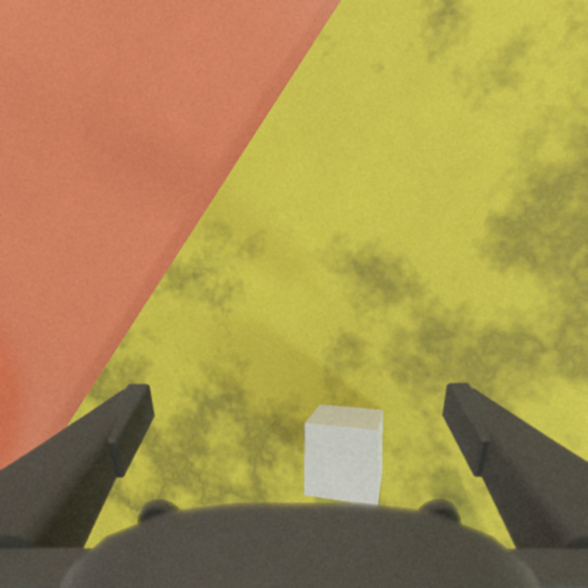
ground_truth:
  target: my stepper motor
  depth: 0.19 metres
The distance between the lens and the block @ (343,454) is 0.114 metres.
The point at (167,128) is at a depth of 0.158 metres.
